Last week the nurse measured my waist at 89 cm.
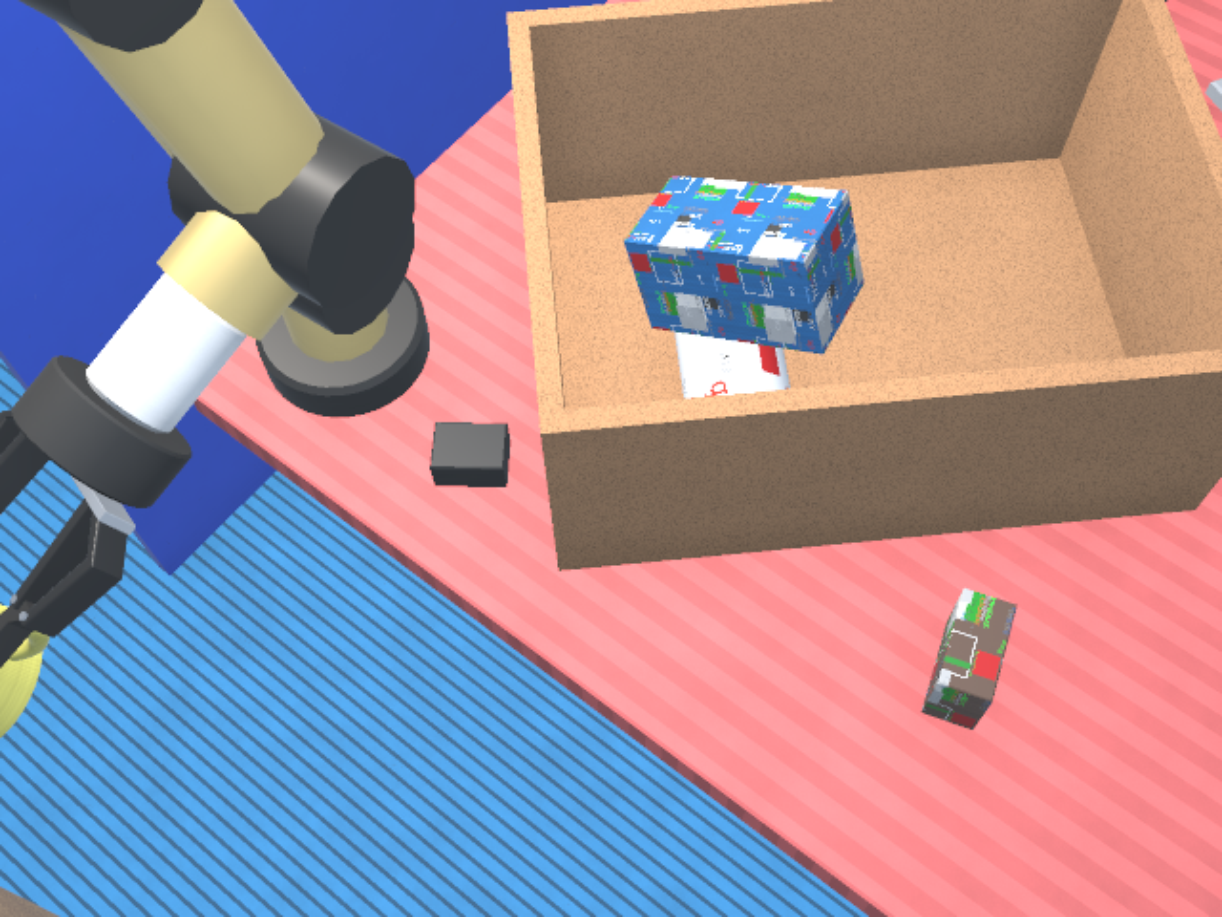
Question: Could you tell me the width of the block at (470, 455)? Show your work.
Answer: Distance ≈ 85.0 cm
Opposite edges: (432, 454), (508, 454)
Span in pixels = 508 - 432 = 76 px
Focal length ≈ 1360 px
Physical span = distance × span in pixels / focal length = 85.0 × 76 / 1360 = 4.8 cm
